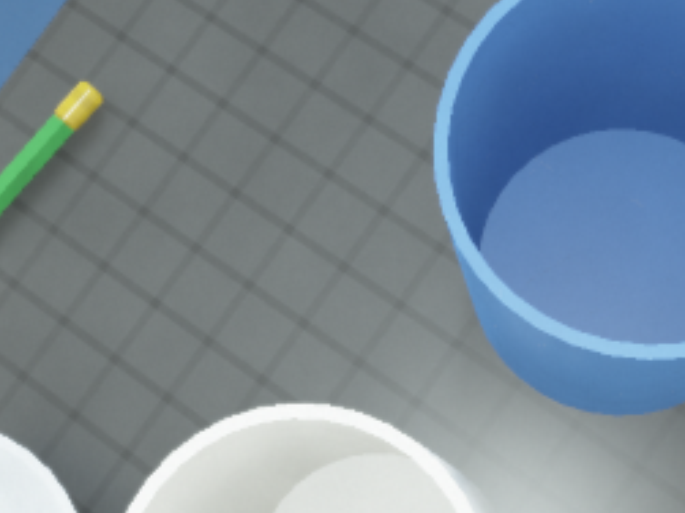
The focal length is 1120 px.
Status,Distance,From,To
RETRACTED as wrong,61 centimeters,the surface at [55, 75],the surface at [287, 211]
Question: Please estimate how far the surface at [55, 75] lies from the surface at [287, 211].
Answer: 10 centimeters

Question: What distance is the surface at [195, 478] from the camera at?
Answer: 25 centimeters

